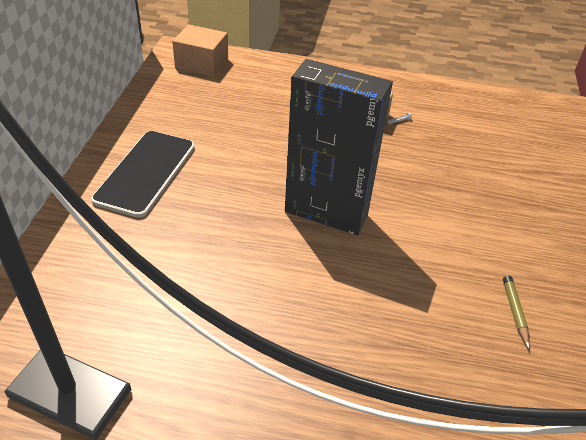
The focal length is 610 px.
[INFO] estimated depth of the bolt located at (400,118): 86.1 centimetres
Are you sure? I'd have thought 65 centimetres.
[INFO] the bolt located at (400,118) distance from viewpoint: 86.1 centimetres
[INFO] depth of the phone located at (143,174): 75.2 centimetres
